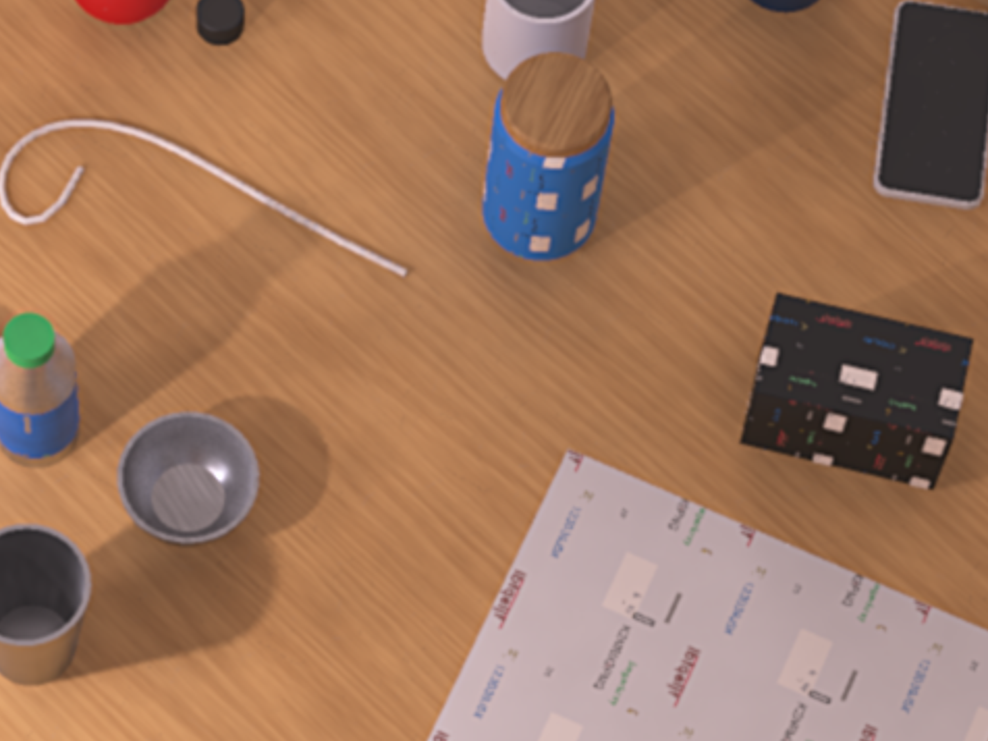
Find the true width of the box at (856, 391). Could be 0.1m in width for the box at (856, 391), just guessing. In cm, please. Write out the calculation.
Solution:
Distance ≈ 242.6 cm
Edges: (756, 367), (958, 415)
Span in pixels = √((958 - 756)² + (415 - 367)²) = 208 px
Focal length ≈ 4100 px
Physical span = distance · span in pixels / focal length = 242.6 · 208 / 4100 = 12.3 cm
